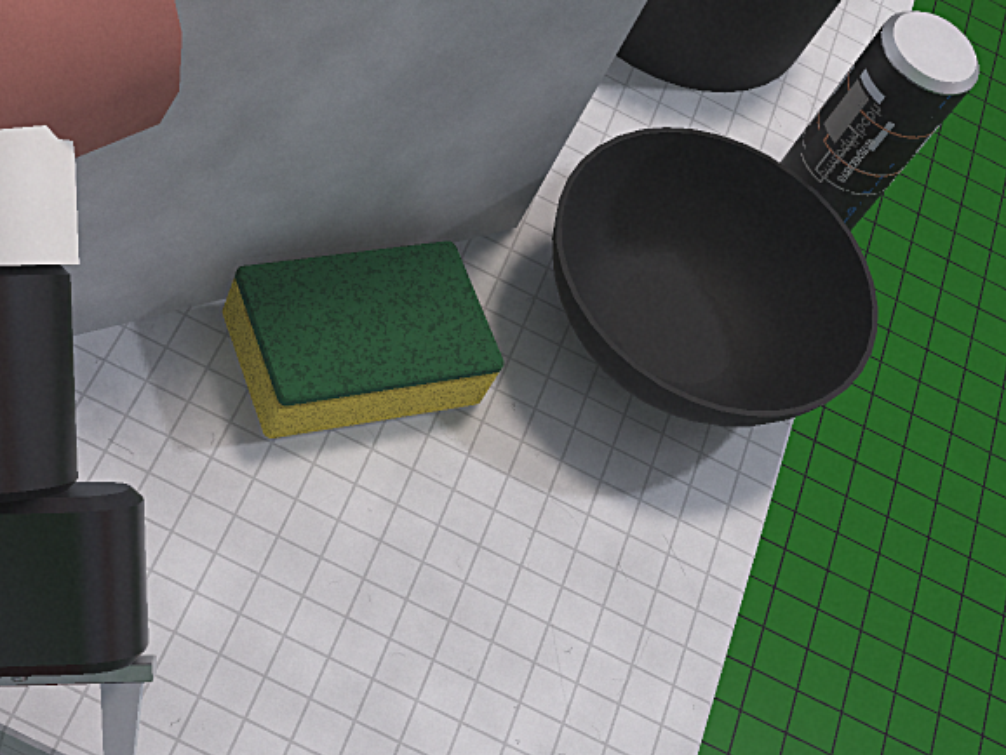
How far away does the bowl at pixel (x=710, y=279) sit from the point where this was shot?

approx. 89.5 cm

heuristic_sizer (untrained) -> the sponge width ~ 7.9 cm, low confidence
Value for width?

approx. 7.8 cm

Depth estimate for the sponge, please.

approx. 77.4 cm

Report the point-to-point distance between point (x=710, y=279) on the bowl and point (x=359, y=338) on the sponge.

approx. 22 cm

